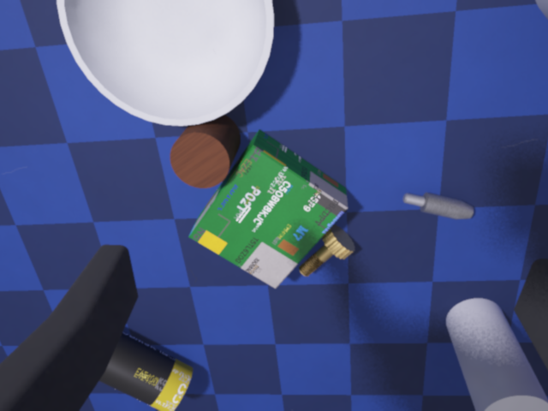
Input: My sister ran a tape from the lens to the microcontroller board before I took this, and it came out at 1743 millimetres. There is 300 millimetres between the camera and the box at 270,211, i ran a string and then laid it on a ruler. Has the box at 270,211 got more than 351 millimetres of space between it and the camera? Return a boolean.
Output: false
